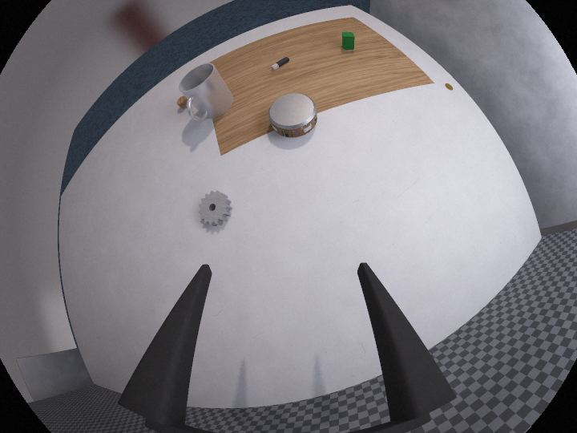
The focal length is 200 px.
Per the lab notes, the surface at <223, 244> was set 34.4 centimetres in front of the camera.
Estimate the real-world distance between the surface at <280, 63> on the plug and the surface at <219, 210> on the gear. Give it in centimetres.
38.6 centimetres.
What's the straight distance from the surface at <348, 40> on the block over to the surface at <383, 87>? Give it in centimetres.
17.2 centimetres.
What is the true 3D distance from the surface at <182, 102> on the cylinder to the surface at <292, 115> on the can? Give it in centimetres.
32.7 centimetres.
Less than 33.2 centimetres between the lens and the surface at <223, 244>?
No.
